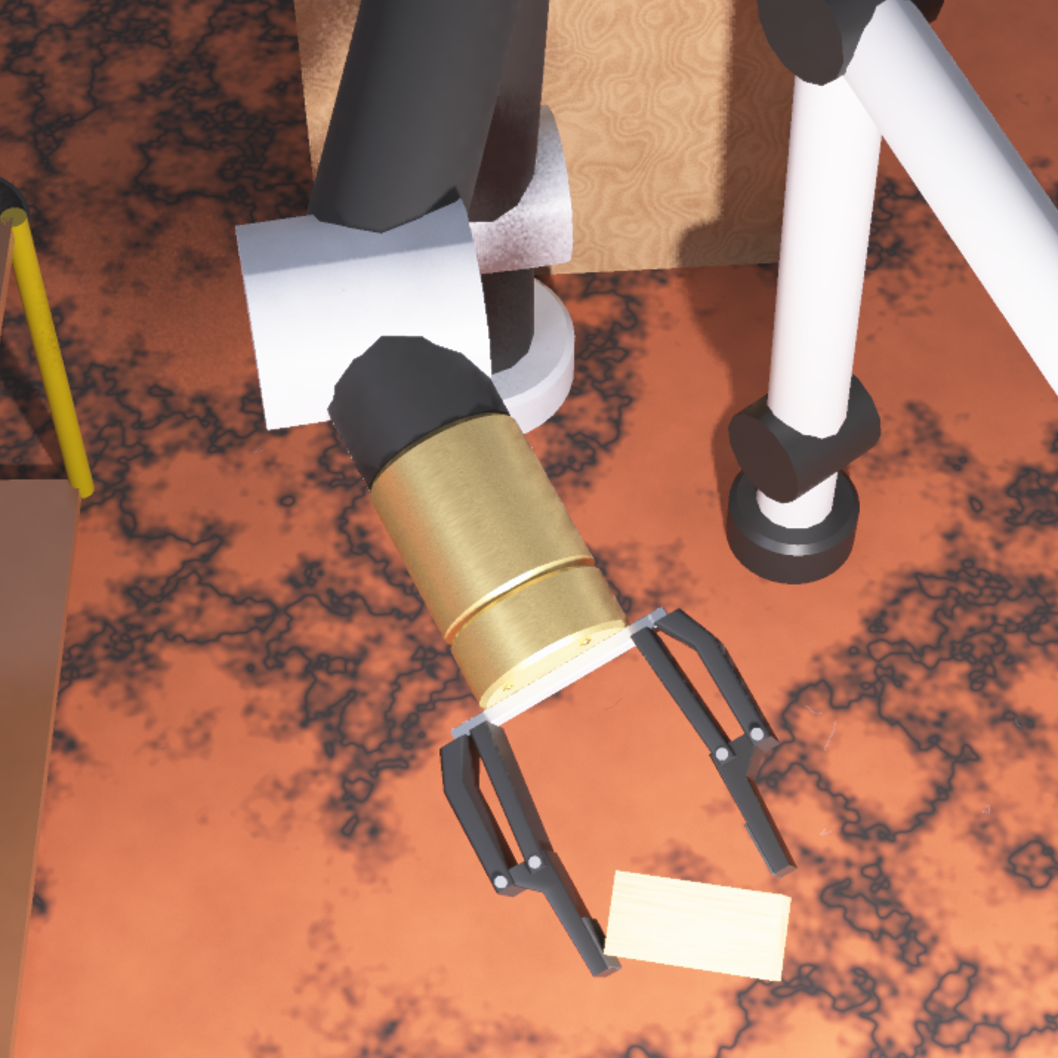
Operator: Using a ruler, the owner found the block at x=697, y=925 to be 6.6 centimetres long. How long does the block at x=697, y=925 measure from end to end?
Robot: 6.6 centimetres
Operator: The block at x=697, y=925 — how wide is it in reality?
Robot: 3.1 centimetres
